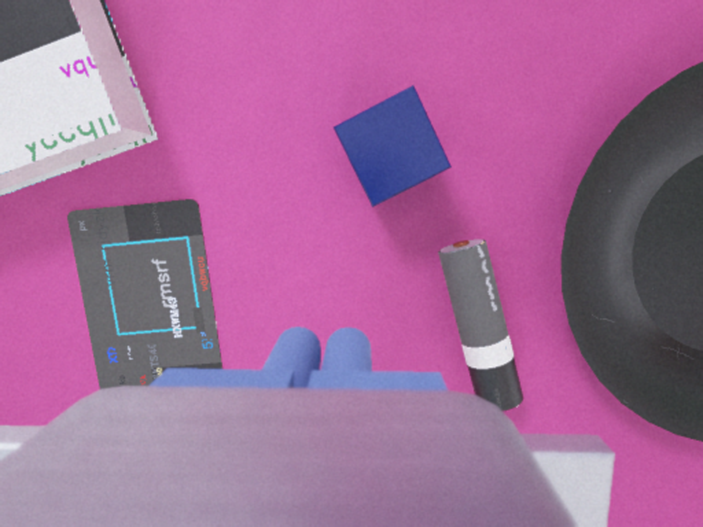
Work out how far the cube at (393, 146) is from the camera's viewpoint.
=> 15.5 cm
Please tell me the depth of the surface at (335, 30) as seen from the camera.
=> 17.7 cm
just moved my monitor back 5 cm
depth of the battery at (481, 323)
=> 17.5 cm
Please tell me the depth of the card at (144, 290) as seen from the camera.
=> 19.4 cm
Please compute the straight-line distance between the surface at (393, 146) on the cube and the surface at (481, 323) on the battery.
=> 7.3 cm
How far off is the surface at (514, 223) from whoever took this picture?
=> 18.7 cm
